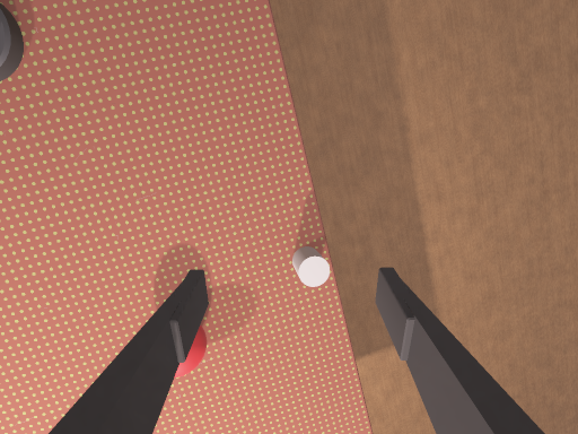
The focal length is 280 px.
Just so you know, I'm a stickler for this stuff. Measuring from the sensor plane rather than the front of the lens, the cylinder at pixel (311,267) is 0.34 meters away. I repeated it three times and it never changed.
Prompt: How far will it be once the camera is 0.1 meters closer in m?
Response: 0.24

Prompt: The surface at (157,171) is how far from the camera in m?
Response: 0.339

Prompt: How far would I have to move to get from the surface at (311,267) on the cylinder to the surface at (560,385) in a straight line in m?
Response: 1.98

